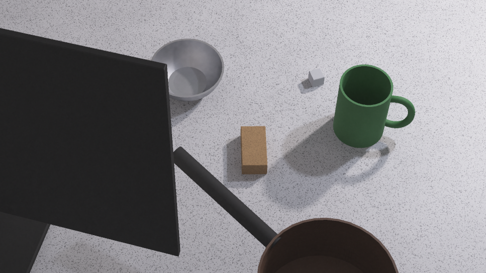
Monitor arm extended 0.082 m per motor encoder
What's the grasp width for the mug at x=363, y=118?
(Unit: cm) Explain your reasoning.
Depth ~ 133.9 cm
Edges: (333, 122), (393, 88)
Size in pixels = sqrt((393 - 333)**2 + (122 - 88)**2) = 69 px
Focal length ~ 960 px
Actual size = depth * size in pixels / focal length = 133.9 * 69 / 960 = 9.6 cm
